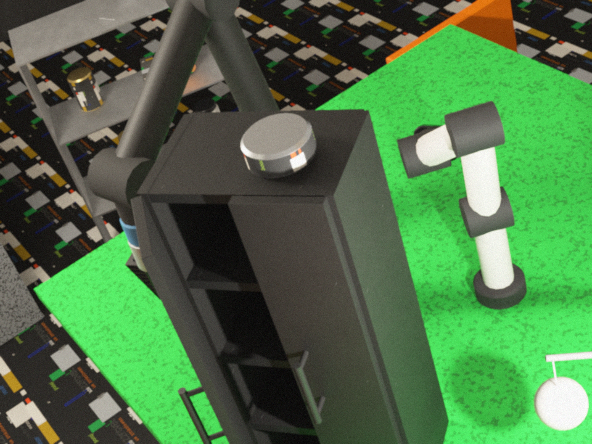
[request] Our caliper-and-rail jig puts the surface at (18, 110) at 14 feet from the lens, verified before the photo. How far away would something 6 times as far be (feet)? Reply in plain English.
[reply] It works out to 84 feet.
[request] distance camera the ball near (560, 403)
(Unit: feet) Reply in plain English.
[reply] 4.2 feet from the camera.
